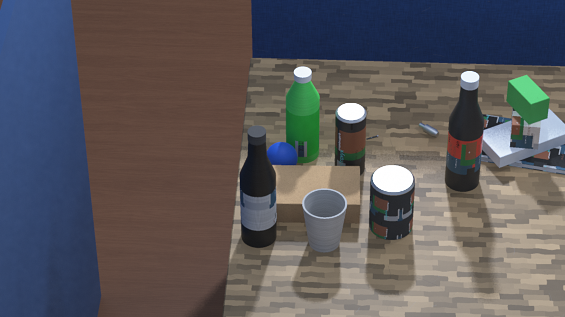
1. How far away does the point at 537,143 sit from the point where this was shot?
about 3.13 m
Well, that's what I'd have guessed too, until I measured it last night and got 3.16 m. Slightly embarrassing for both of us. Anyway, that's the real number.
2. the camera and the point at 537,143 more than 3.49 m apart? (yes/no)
no
